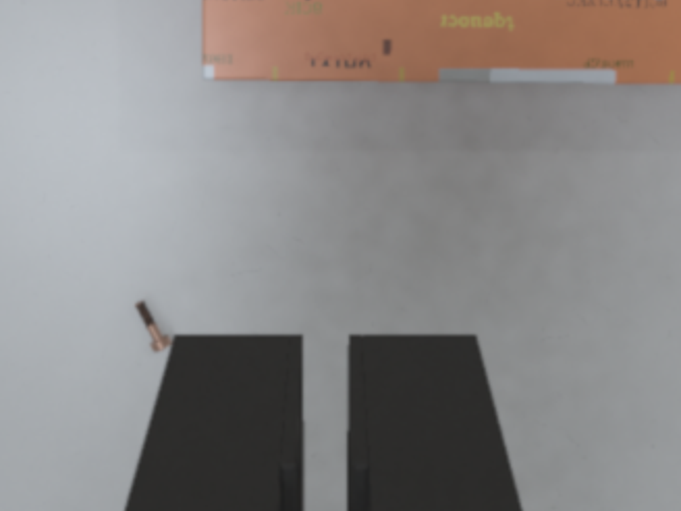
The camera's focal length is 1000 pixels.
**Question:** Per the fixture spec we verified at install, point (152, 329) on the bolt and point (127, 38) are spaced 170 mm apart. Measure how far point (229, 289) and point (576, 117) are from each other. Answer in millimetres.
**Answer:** 235

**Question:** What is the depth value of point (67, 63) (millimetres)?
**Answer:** 569

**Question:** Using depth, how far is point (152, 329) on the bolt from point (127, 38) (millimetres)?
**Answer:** 170

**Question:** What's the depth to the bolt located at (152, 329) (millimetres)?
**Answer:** 593

